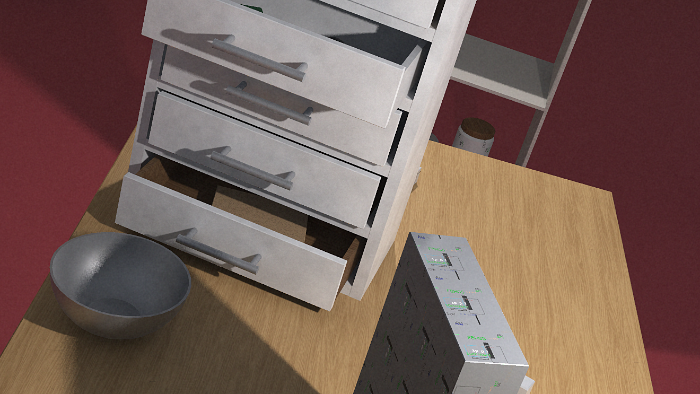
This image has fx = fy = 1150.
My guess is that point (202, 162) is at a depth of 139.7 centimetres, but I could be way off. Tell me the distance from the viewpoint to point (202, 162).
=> 149 centimetres
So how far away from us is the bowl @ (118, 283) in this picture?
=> 139.8 centimetres
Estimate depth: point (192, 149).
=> 148.6 centimetres
